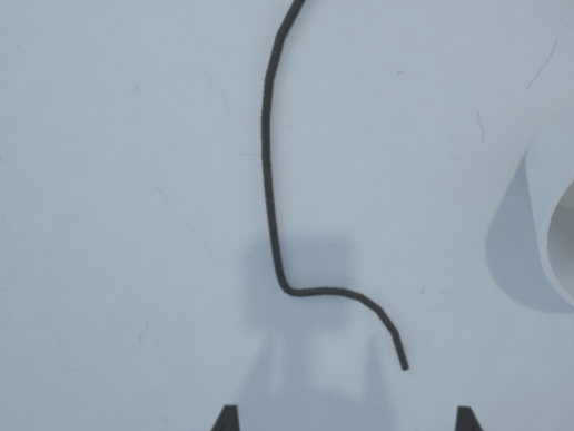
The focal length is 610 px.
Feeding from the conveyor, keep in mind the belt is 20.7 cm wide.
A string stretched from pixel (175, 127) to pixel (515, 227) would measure 17.6 cm.
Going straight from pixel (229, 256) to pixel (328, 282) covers 5.5 cm.
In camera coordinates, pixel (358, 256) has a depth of 32.1 cm.
